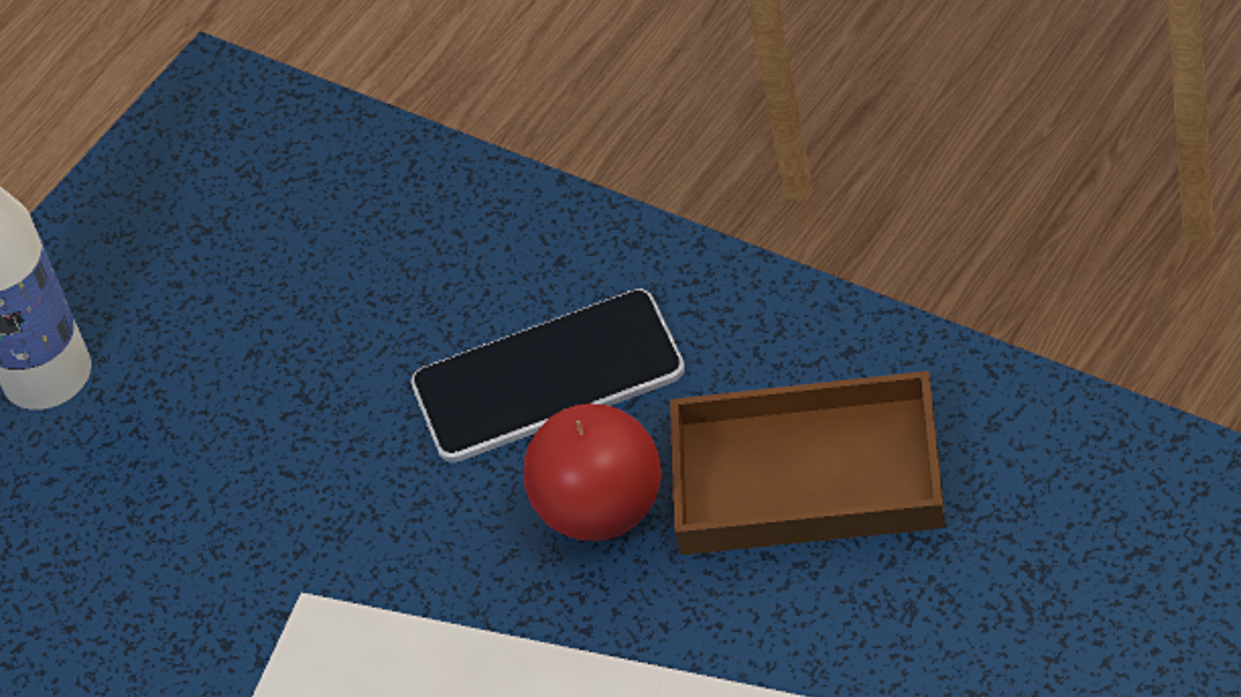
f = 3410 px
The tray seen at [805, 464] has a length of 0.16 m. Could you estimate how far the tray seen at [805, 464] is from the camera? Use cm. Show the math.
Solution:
Physical size ~ 16.0 cm (given)
Opposite edges: (673, 476), (938, 449)
Size in the image = sqrt((938 - 673)**2 + (476 - 449)**2) = 266 px
Depth = focal length * physical size / size in the image = 3410 * 16.0 / 266 = 205.1 cm
